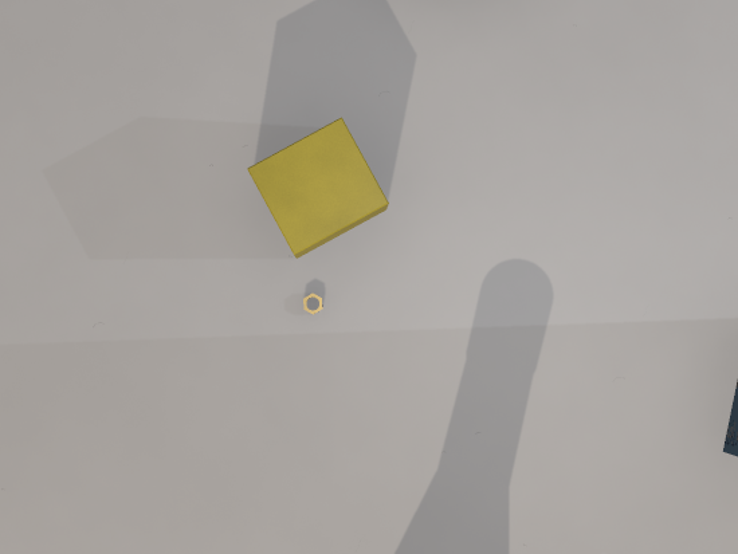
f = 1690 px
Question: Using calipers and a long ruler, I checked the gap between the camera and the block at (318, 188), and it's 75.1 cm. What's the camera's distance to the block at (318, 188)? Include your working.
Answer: Depth = 75.1 cm (given)
No estimate is needed, so the answer is 75.1 cm.
